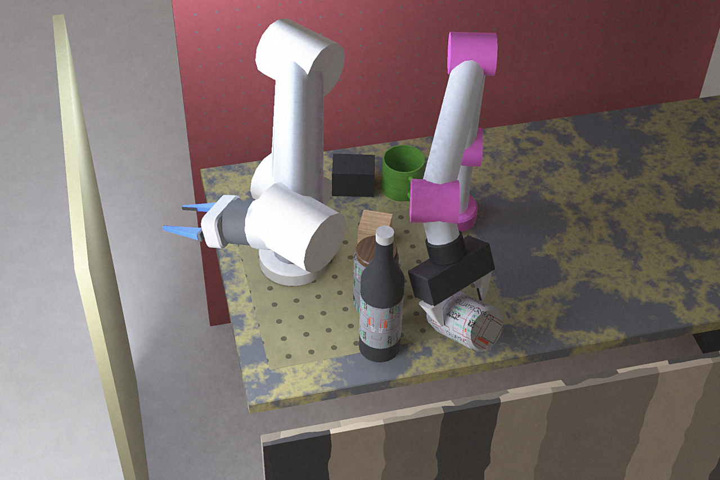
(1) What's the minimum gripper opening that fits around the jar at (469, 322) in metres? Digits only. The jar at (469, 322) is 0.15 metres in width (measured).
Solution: 0.15
